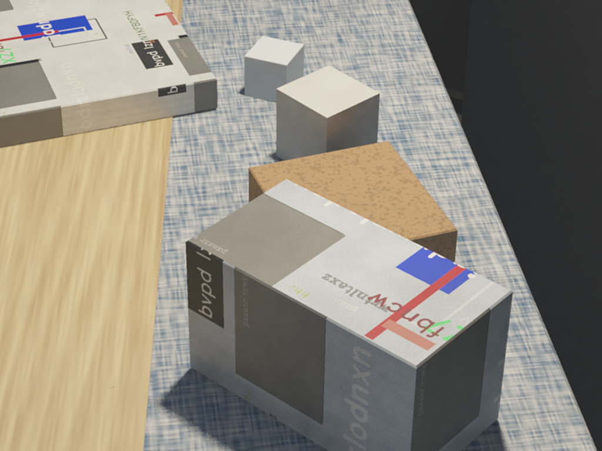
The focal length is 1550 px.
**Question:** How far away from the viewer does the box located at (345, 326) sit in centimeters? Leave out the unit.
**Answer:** 63

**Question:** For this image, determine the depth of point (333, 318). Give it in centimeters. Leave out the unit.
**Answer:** 64

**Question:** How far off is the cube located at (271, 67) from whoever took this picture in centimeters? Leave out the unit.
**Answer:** 91

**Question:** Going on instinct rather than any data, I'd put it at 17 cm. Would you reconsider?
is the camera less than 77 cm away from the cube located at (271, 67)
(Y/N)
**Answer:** N.

